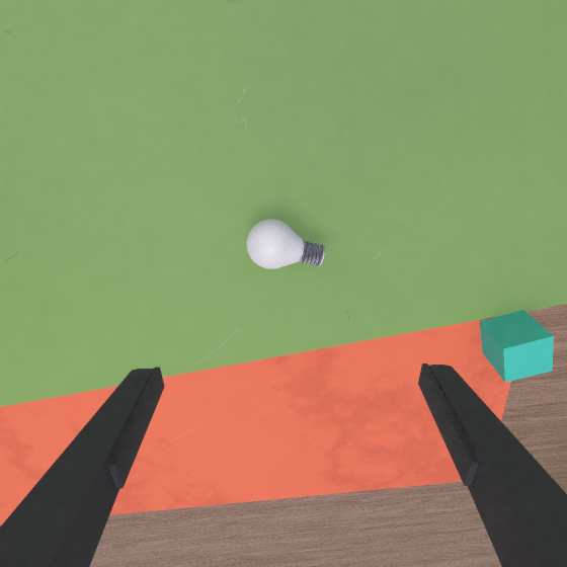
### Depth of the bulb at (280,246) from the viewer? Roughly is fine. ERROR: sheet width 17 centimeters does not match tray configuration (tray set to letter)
roughly 20 centimeters

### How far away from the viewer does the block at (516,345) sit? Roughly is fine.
roughly 23 centimeters

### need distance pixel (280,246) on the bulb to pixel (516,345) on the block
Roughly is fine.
roughly 17 centimeters

